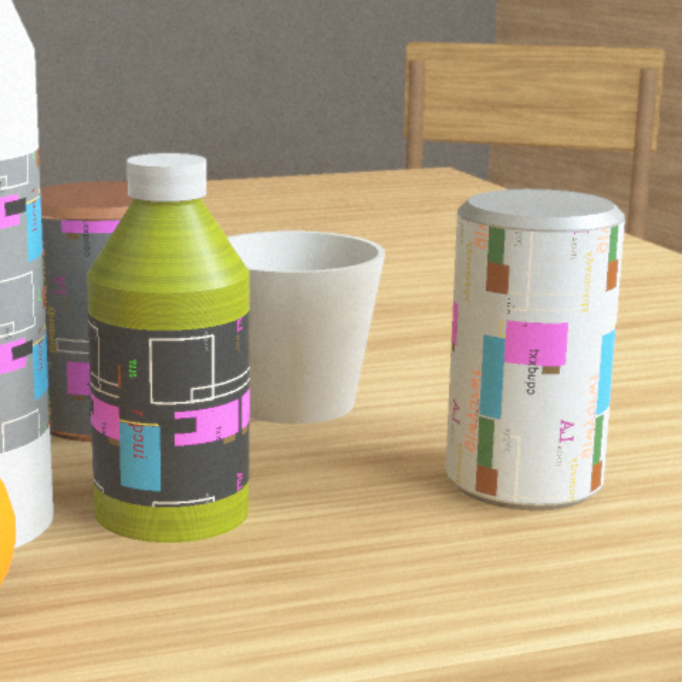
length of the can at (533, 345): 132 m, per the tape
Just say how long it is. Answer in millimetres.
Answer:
About 132 mm, going by the photo. Is 132 m a typo?
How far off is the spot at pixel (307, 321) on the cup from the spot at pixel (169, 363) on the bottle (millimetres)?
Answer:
about 139 mm
